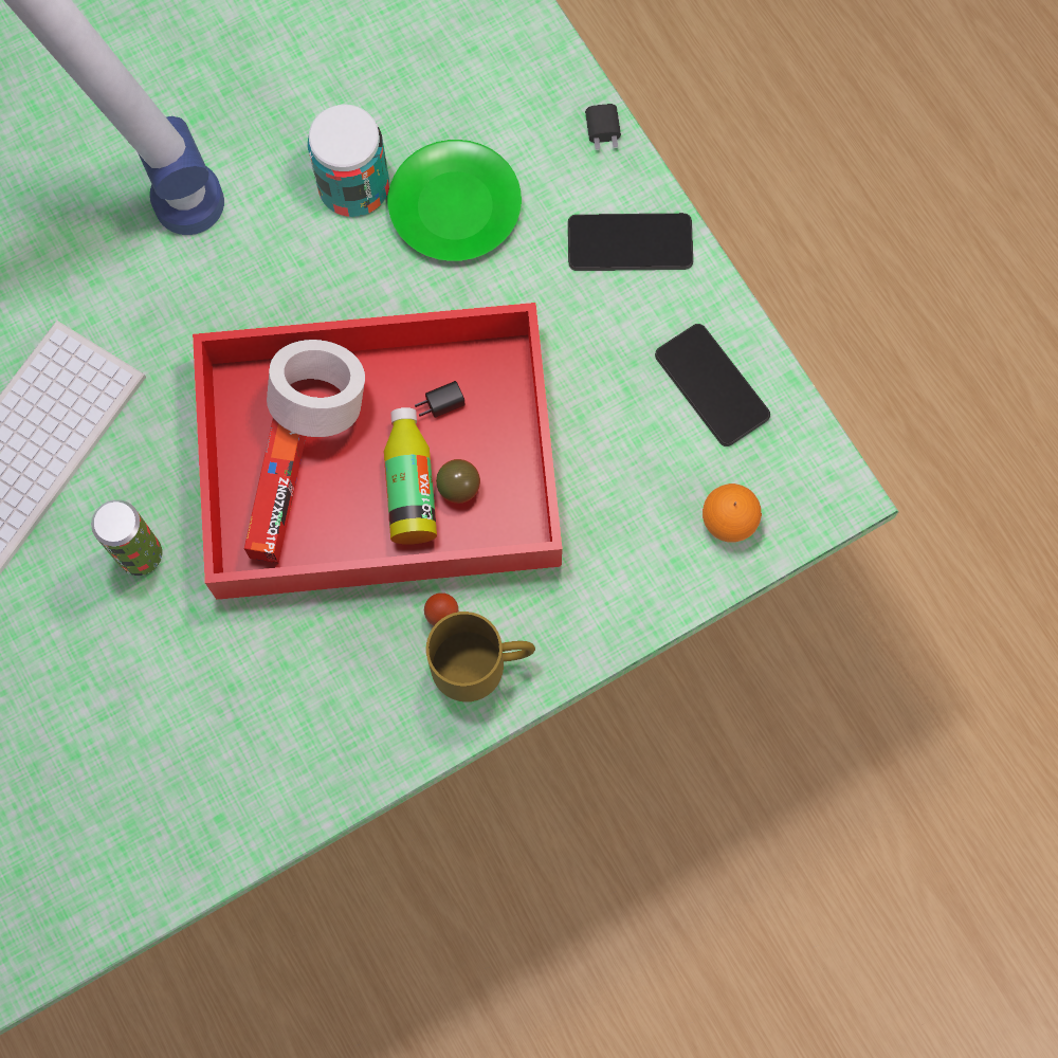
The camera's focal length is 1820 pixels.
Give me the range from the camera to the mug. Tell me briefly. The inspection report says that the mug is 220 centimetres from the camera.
220 centimetres from the camera.

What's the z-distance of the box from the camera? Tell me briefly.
It's 221 centimetres away.

